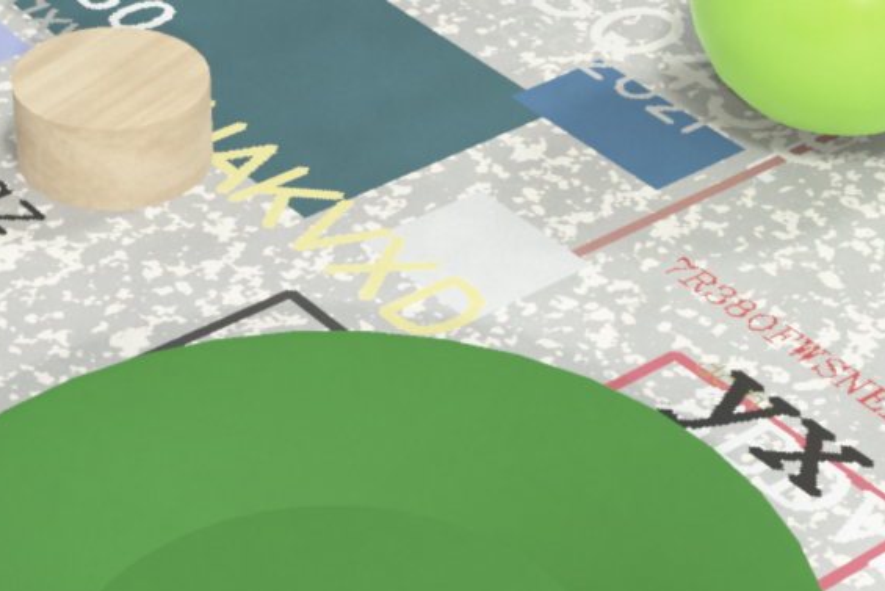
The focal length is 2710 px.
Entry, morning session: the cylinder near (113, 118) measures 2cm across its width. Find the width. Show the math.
Real span ≈ 2.0 cm (given)
No estimate is needed, so the answer is 2.0 cm.
